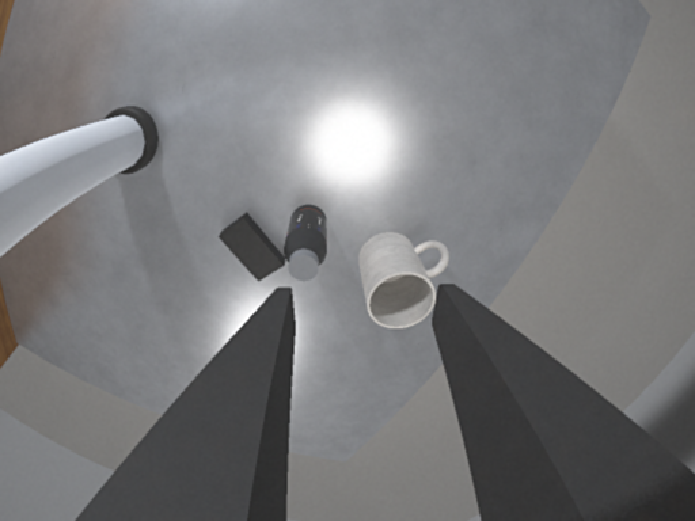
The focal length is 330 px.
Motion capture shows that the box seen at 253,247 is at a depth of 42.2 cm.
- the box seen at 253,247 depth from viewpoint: 42.2 cm
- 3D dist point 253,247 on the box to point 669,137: 241.3 cm
